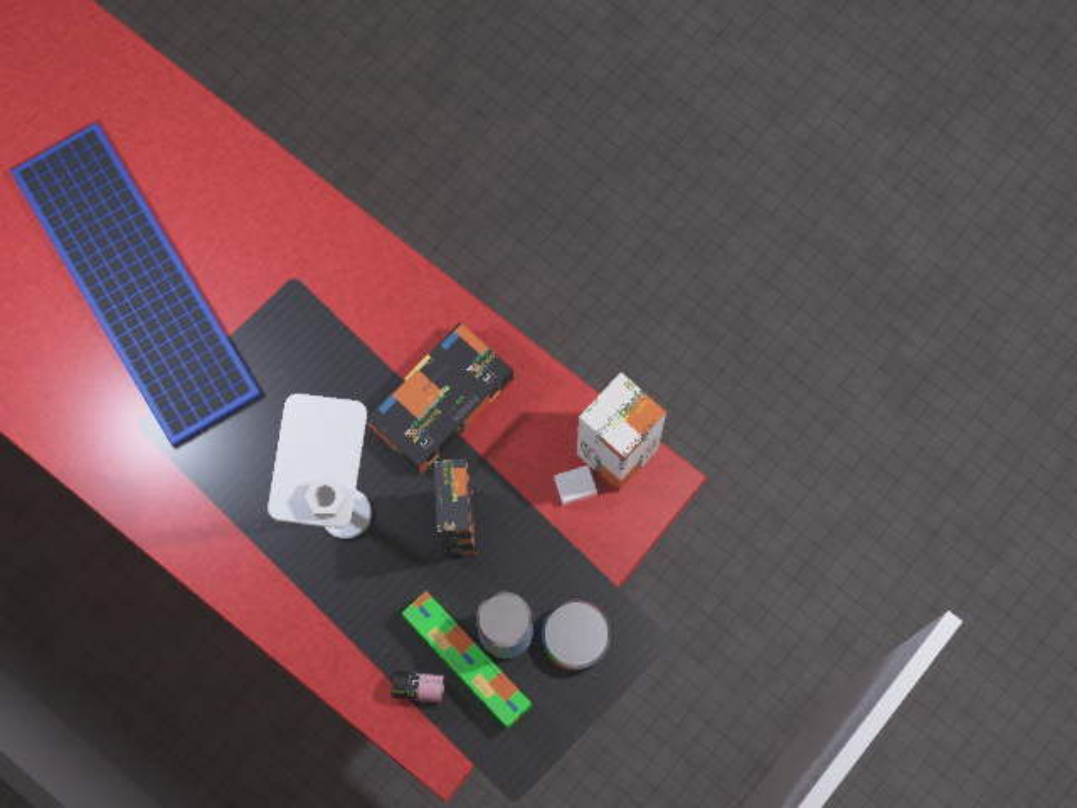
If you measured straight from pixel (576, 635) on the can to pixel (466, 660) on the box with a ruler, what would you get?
It comes to 0.14 m.
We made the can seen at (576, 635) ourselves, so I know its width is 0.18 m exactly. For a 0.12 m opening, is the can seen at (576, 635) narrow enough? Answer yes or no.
No
